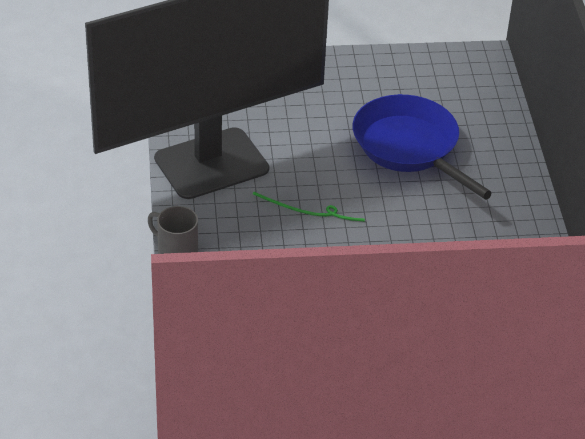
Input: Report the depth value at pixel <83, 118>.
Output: I'd estimate 486 cm.
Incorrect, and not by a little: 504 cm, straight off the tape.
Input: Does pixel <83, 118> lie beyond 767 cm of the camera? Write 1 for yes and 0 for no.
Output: 0
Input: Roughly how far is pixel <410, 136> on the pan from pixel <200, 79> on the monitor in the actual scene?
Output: It comes to 57 cm.
